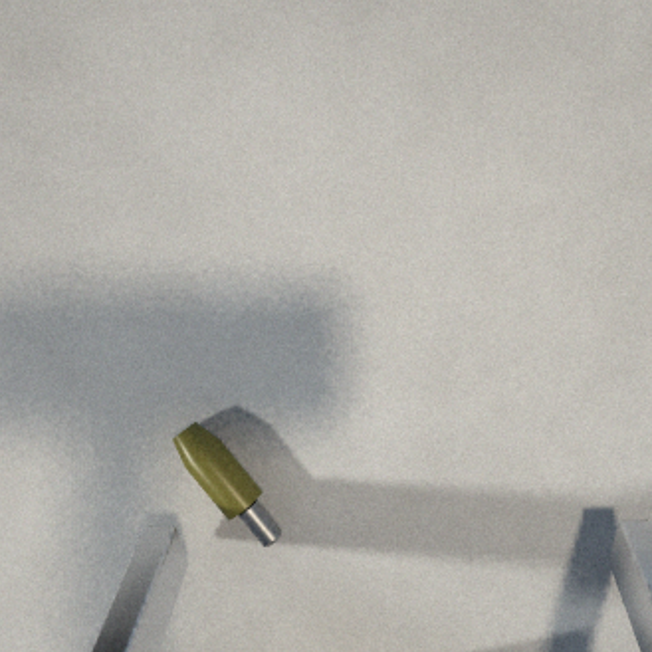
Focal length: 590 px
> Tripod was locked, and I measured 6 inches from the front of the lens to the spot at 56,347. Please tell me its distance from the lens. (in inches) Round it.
6 inches
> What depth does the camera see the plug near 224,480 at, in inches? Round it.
5 inches
